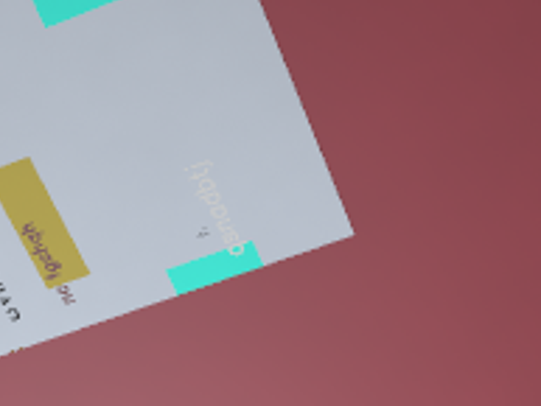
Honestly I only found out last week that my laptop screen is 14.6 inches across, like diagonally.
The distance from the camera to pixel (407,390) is 19.3 inches.
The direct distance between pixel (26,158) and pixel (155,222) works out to 1.8 inches.
